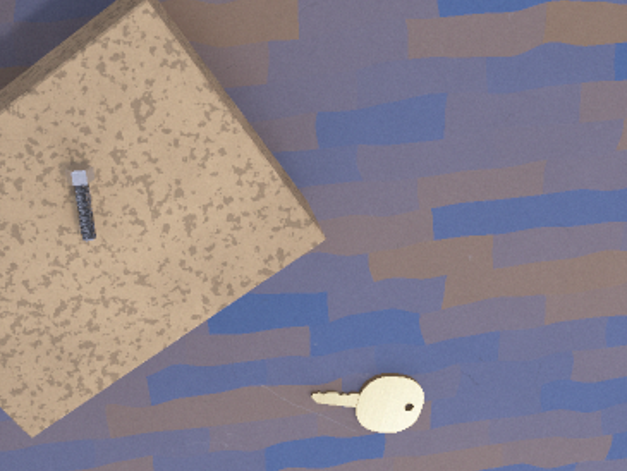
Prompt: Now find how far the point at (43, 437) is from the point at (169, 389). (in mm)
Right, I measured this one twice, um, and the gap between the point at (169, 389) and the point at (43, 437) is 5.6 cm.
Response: 56 mm

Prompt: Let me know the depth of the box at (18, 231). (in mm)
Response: 292 mm

